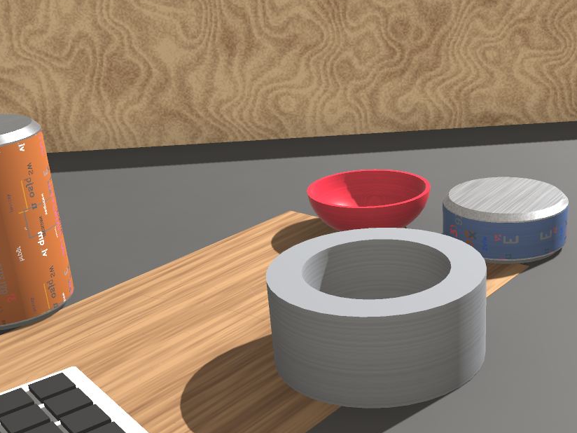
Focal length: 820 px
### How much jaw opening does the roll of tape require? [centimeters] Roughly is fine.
About 10 cm

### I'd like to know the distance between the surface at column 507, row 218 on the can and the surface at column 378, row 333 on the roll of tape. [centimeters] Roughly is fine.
About 18 cm

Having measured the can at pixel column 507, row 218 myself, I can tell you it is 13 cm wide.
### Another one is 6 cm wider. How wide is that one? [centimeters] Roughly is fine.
19 cm

